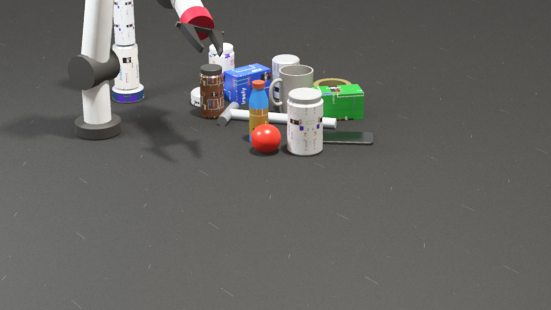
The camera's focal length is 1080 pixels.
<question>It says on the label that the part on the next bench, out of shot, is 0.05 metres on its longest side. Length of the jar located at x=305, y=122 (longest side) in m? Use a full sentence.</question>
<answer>The longest visible dimension of the jar located at x=305, y=122 is 0.16 metres.</answer>
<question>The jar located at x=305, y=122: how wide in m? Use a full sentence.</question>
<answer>Measured across, the jar located at x=305, y=122 comes to 0.08 metres.</answer>
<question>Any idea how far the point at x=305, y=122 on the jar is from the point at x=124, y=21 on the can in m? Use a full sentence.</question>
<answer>Measured in 3D, the distance from the point at x=305, y=122 on the jar to the point at x=124, y=21 on the can is 0.63 metres.</answer>
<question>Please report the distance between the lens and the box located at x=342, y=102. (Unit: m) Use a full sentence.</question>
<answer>Seen from the camera, the box located at x=342, y=102 lies at a depth of 2.8 metres.</answer>
